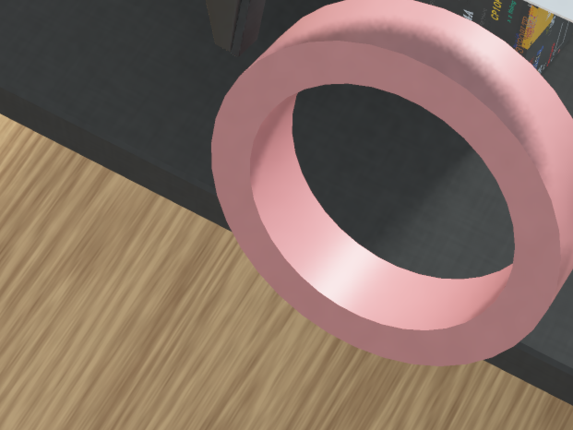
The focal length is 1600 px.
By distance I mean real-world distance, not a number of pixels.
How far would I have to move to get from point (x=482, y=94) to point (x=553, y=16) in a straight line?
Approximately 28.7 cm.
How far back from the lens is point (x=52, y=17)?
Approximately 71.1 cm.
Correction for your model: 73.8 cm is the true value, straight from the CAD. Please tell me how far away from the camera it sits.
73.8 cm.
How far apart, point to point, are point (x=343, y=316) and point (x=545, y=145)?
Approximately 8.9 cm.
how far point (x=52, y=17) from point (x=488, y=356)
Approximately 36.4 cm.
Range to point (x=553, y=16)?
Approximately 68 cm.
